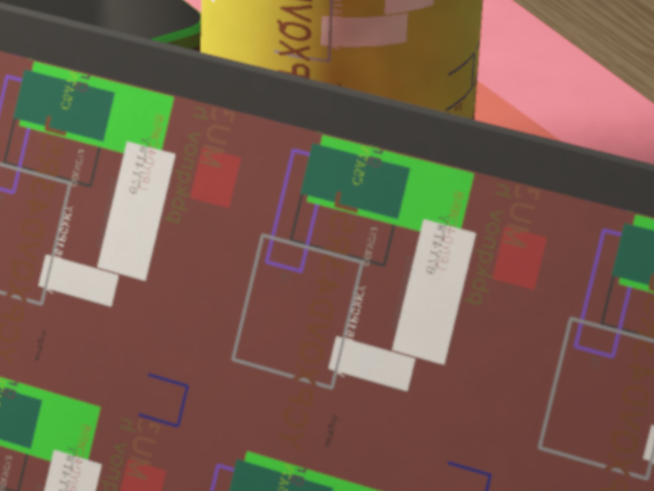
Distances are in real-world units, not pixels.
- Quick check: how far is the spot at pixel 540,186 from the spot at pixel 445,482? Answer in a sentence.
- I'd say 5.6 cm.
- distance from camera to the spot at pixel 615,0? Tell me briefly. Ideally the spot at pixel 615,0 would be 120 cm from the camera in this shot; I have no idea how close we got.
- 233.1 cm, roughly.
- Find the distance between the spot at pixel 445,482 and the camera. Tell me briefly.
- Estimated at 53.2 cm.
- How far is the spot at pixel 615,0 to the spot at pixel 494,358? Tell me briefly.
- Just about 182.5 cm.
